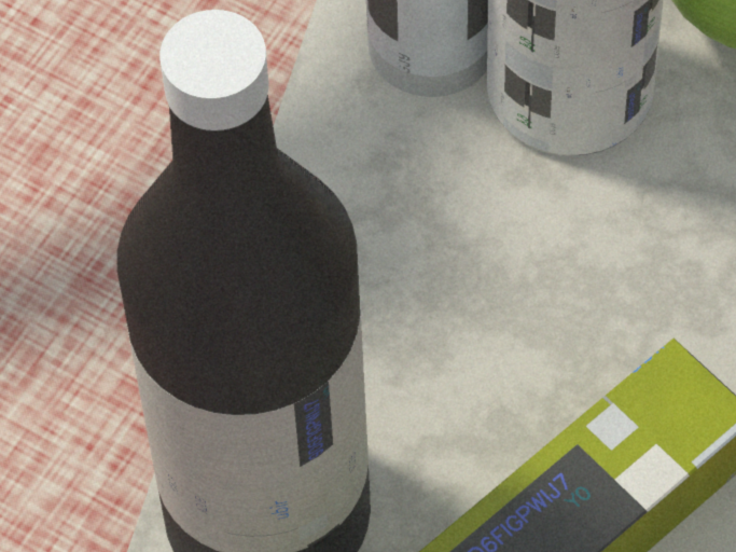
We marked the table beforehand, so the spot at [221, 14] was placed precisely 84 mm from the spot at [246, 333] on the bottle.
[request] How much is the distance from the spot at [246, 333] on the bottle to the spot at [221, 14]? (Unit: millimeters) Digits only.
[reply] 84
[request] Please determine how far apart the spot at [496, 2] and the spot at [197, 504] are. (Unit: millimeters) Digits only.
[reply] 166
